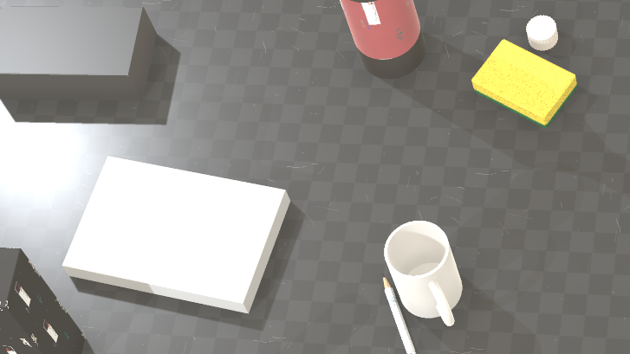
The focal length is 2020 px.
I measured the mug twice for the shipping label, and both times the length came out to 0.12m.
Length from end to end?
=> 0.12m
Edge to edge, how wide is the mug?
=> 0.07m
